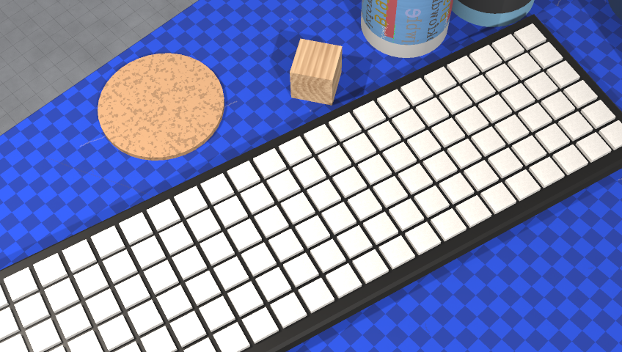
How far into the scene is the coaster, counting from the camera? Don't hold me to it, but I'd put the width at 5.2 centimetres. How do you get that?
True size ≈ 8.8 cm
Opposite edges: (97, 107), (224, 107)
Apparent size = 224 - 97 = 127 px
Focal length ≈ 880 px
Distance from the camera = focal length × true size / apparent size = 880 × 8.8 / 127 = 61.0 cm
